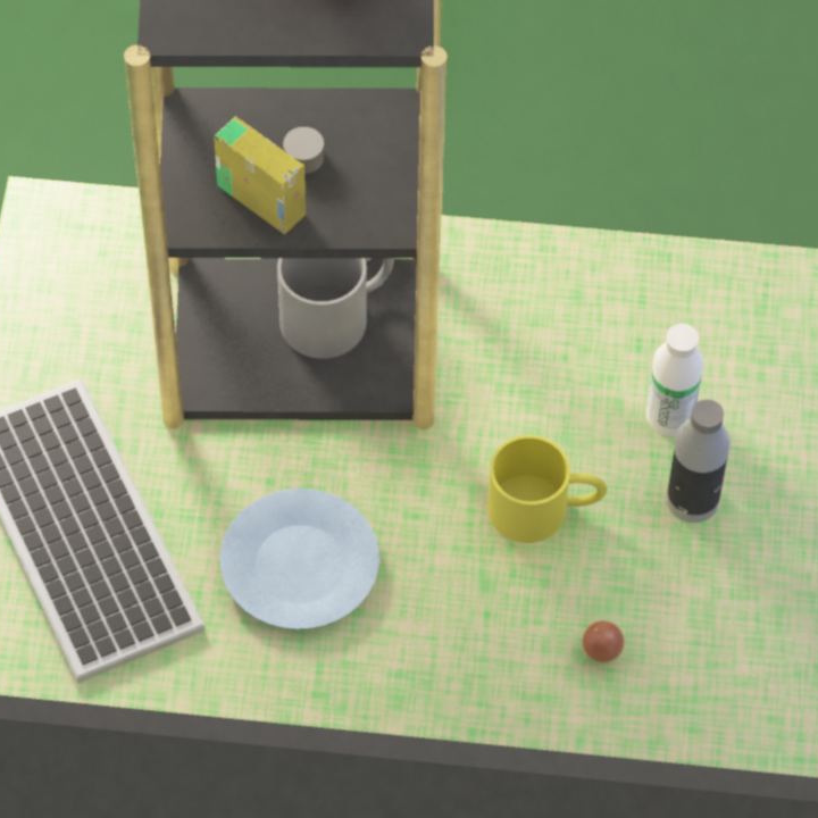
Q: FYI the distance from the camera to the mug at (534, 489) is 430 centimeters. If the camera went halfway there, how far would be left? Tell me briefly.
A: It works out to 215 centimeters.
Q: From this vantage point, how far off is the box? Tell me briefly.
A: Measured from the camera, the box is 396 centimeters away.
